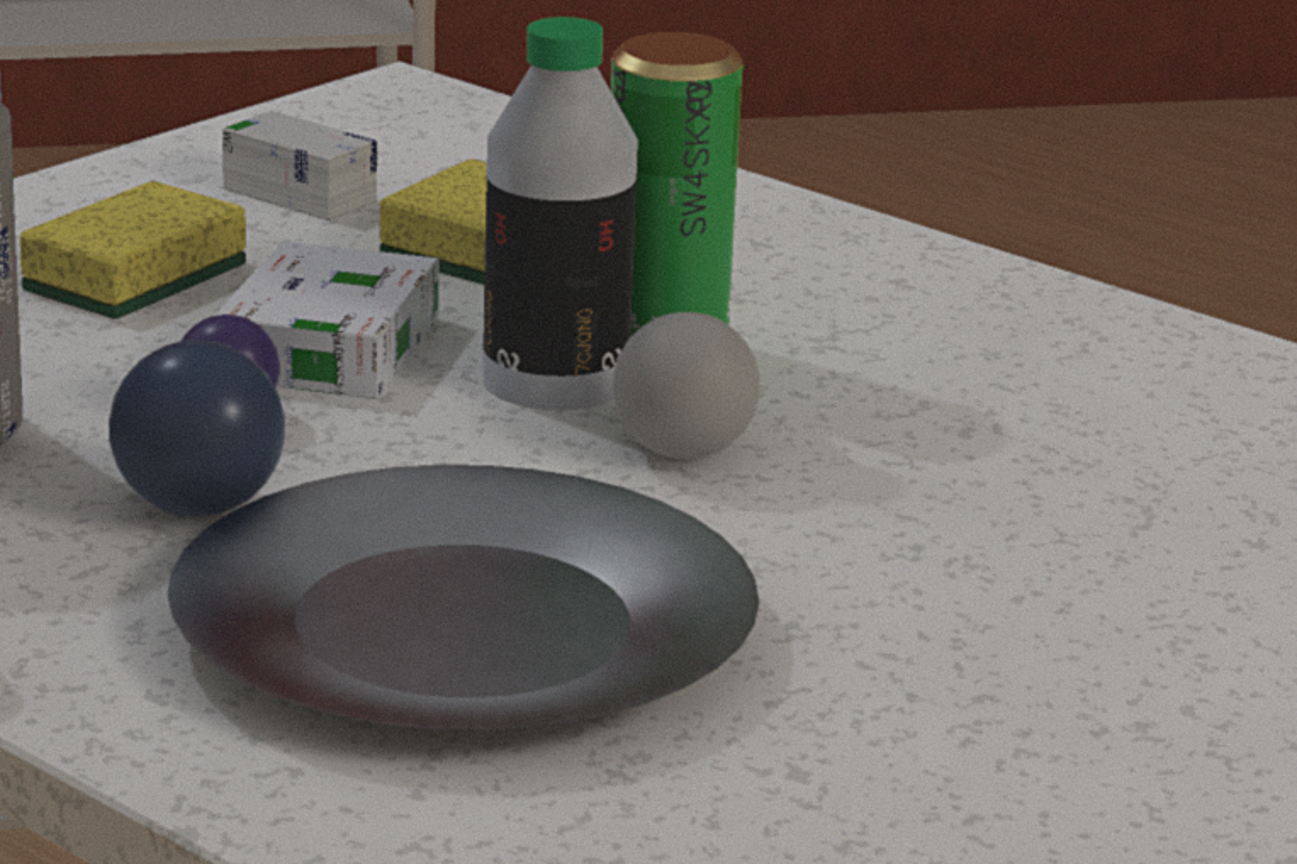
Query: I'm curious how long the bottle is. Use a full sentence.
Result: The true length of the bottle, not its pixel size, is 0.16 metres.
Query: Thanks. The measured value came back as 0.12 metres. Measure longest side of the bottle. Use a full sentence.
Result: The longest visible dimension of the bottle is 0.12 metres.
